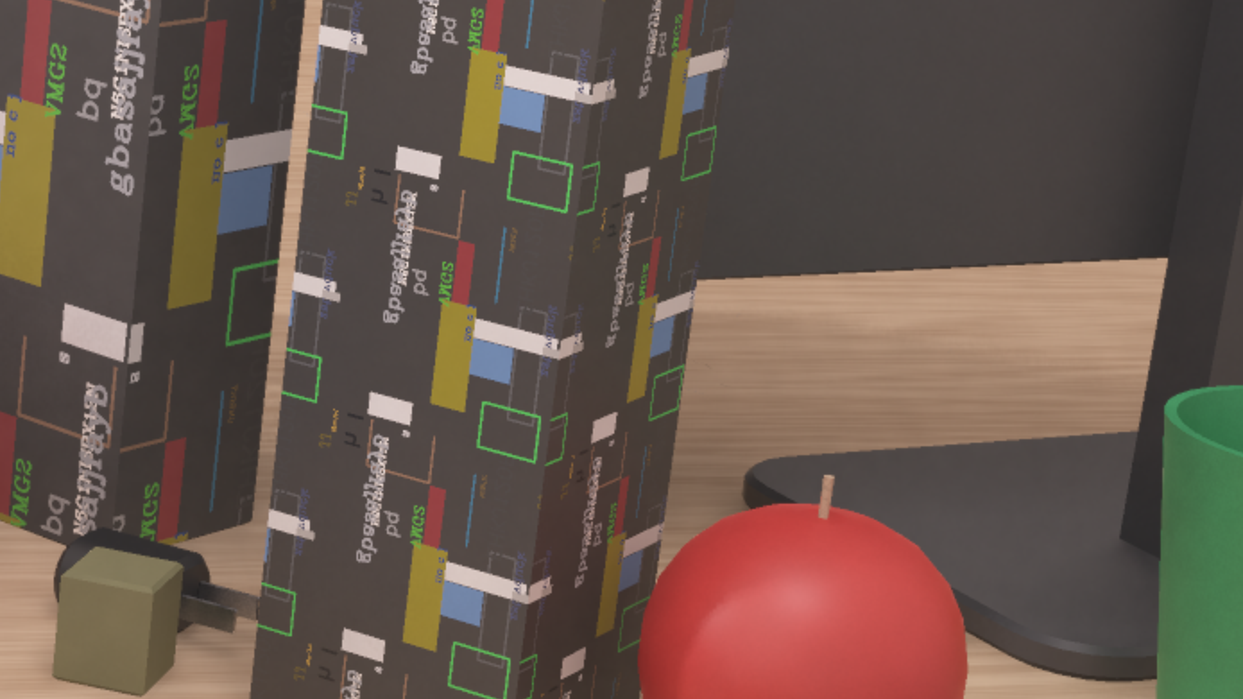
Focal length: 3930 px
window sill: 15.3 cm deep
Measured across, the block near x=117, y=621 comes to 3 cm.
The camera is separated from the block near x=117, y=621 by 98.3 cm.
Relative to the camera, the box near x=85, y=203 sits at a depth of 106.5 cm.
